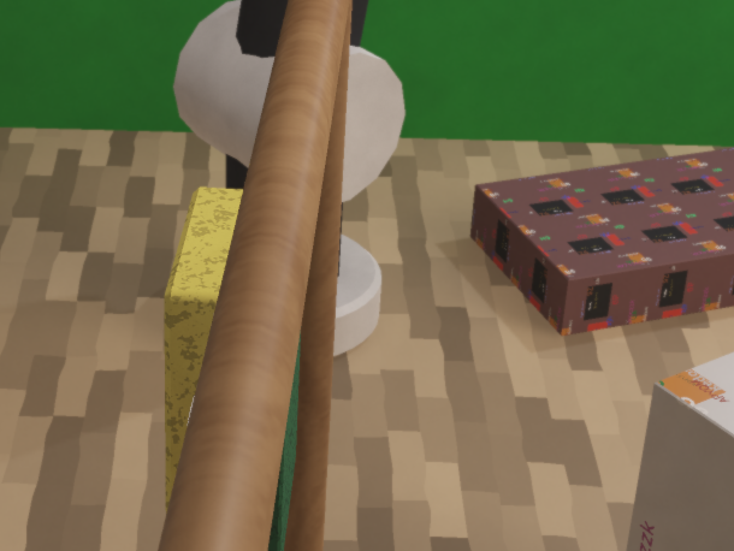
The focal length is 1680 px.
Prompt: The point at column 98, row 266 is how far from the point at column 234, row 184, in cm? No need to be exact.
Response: ~16 cm

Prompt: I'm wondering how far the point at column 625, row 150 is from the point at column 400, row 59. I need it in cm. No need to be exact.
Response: It's about 19 cm.

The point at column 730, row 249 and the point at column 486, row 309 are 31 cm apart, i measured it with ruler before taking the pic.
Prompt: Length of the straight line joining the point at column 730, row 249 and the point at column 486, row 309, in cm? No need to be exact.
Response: It comes to 31 cm.

